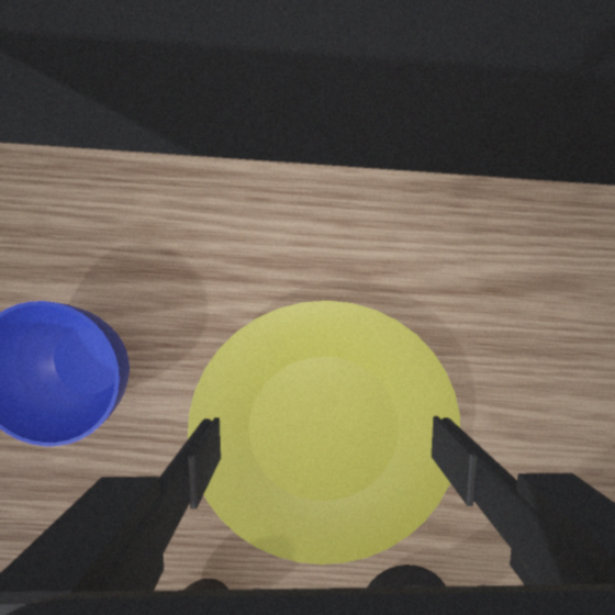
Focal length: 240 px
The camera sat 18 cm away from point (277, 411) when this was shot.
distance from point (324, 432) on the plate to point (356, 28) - 42.9 cm
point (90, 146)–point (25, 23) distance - 31.8 cm
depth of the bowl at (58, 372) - 17.7 cm
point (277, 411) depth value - 18 cm
